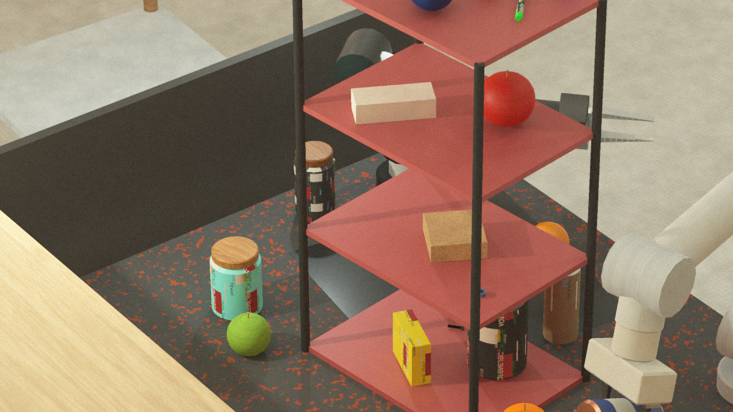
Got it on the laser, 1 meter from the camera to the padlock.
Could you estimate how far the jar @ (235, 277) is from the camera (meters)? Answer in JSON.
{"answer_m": 4.4}

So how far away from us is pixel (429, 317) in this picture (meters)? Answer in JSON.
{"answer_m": 4.44}

